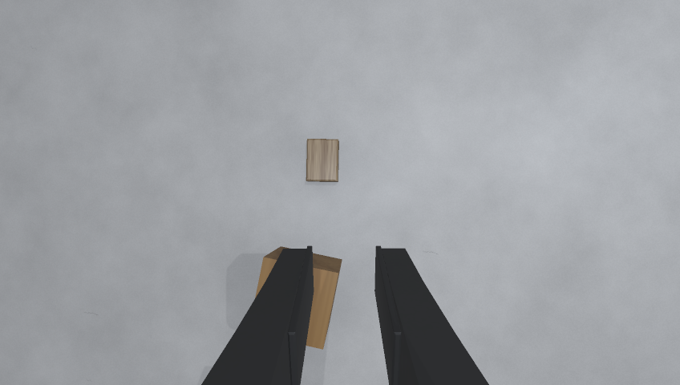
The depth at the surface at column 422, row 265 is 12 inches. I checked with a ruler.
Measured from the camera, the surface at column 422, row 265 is 12 inches away.
